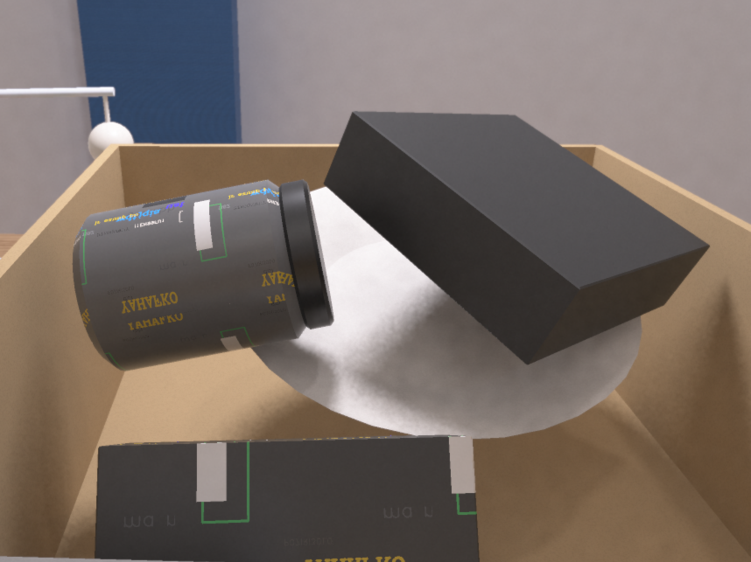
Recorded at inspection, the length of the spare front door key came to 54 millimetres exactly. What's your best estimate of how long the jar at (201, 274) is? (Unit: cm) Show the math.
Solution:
Distance ≈ 34.1 cm
Opposite edges: (77, 299), (321, 251)
Size in the image = √((321 − 77)² + (299 − 251)²) = 249 px
Focal length ≈ 720 px
Physical size = distance × size in the image ÷ focal length = 34.1 × 249 ÷ 720 = 11.8 cm
